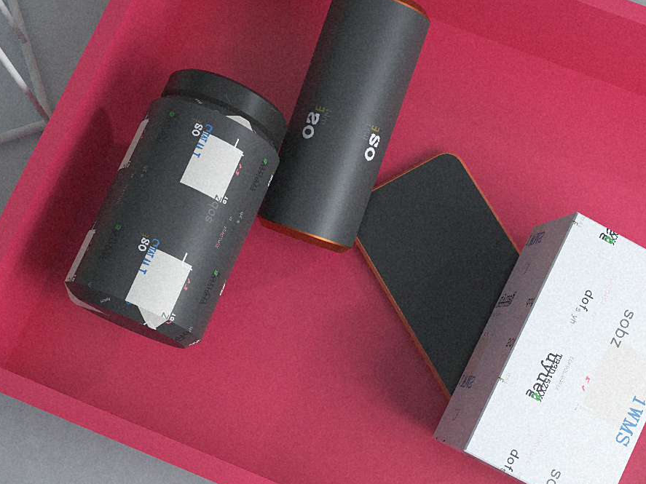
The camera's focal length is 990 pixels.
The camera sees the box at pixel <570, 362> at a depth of 18 inches.
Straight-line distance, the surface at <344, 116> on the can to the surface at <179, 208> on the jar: 3.9 inches.
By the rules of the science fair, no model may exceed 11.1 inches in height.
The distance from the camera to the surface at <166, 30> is 22.7 inches.
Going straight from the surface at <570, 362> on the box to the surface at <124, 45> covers 10.9 inches.
